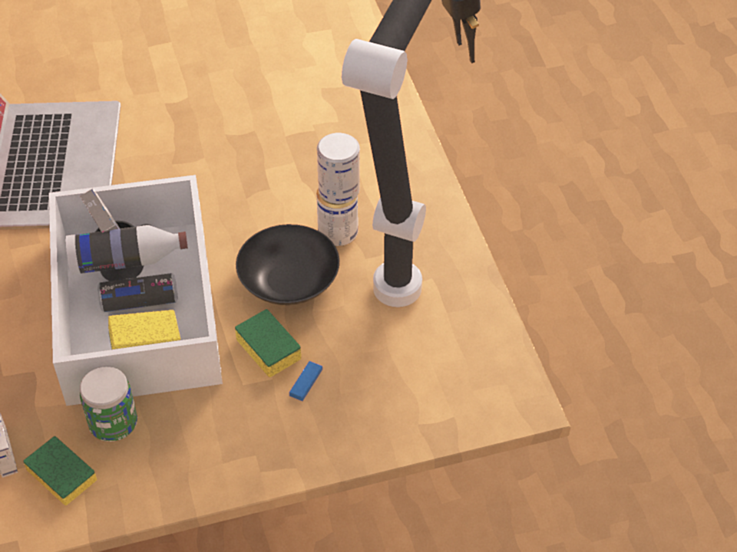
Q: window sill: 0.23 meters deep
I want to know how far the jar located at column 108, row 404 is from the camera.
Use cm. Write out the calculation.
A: True size ≈ 7.8 cm
Edges: (83, 410), (132, 397)
Size in the image = √((132 - 83)² + (410 - 397)²) = 51 px
Focal length ≈ 1300 px
Distance = focal length × true size / size in the image = 1300 × 7.8 / 51 = 198.8 cm
